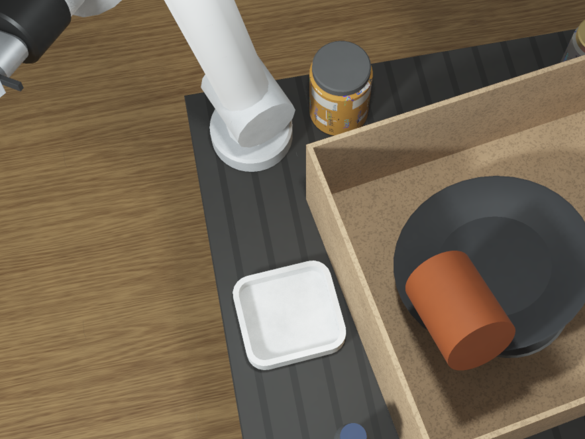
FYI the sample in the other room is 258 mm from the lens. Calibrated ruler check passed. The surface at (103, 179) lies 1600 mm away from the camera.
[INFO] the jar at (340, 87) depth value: 996 mm
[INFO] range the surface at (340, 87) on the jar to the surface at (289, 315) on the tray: 242 mm
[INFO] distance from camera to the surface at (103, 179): 1600 mm
